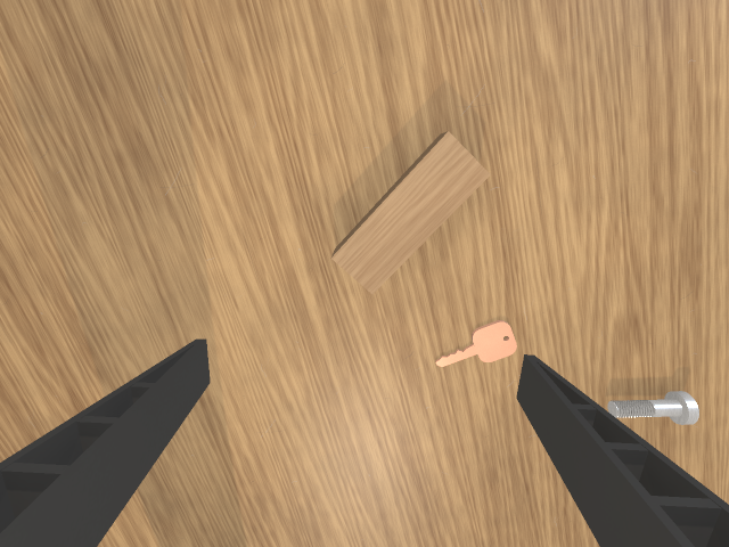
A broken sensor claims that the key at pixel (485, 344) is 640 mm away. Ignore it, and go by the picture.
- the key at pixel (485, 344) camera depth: 271 mm
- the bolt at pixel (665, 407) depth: 269 mm
